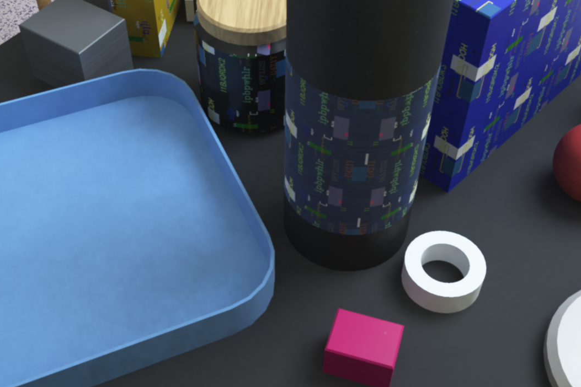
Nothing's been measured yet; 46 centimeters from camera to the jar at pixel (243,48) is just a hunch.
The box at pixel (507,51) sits 51.8 centimeters from the camera.
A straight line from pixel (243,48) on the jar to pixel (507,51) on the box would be 17.9 centimeters long.
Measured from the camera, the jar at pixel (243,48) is 55.9 centimeters away.
